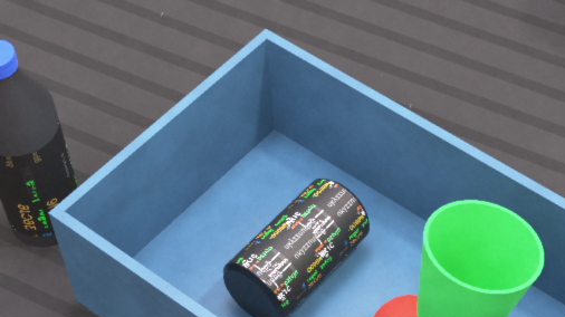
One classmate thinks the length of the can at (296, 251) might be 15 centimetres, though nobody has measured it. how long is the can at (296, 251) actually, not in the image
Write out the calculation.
Depth ≈ 107.2 cm
Edge pixels: (240, 306), (353, 193)
Span in the image = √((353 - 240)² + (306 - 193)²) = 160 px
Focal length ≈ 1280 px
Physical span = depth × span in the image / focal length = 107.2 × 160 / 1280 = 13.4 cm
